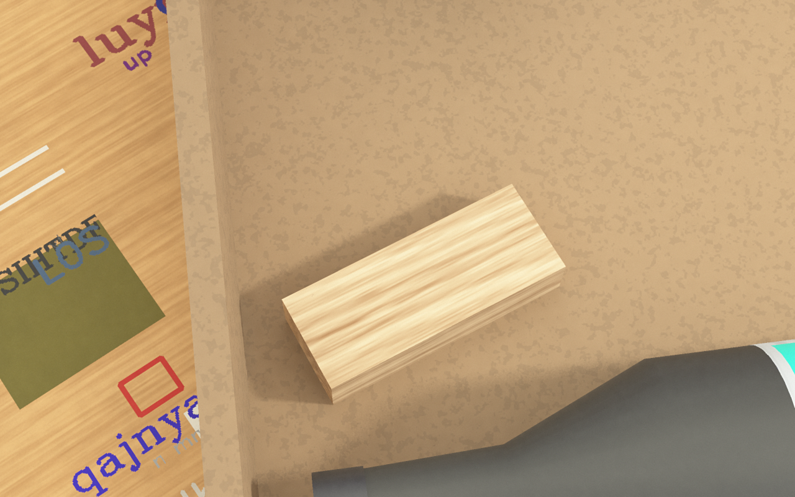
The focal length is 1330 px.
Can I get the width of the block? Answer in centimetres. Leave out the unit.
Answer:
4.2
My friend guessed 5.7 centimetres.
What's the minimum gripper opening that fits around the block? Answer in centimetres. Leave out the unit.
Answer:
4.2
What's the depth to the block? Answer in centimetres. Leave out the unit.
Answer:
48.4
